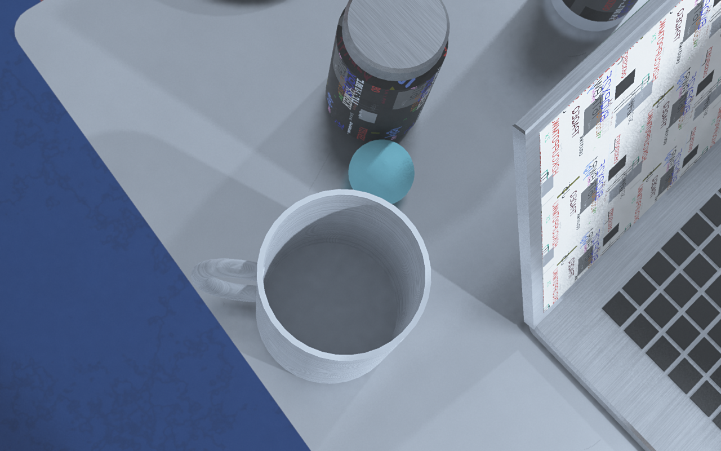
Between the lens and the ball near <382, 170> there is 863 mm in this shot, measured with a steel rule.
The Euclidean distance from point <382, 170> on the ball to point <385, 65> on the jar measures 115 mm.
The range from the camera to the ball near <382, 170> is 863 mm.
